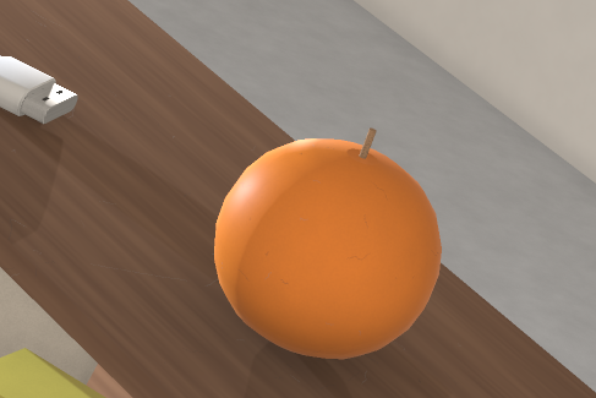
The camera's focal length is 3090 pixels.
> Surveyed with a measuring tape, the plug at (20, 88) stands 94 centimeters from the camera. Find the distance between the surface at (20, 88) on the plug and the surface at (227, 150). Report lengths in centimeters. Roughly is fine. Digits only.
7
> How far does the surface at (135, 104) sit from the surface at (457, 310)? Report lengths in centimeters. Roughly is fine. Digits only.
13
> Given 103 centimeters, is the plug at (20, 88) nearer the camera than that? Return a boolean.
true
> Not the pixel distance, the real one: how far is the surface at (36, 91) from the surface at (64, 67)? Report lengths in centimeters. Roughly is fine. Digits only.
5
